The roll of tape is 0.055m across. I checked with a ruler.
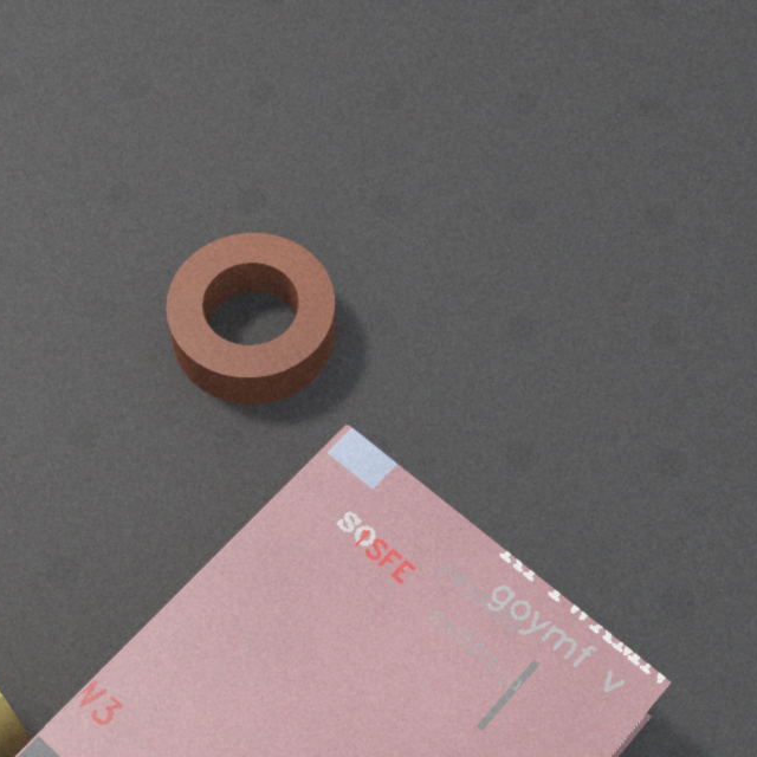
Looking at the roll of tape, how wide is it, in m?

0.055m

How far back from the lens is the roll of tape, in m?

0.539m.

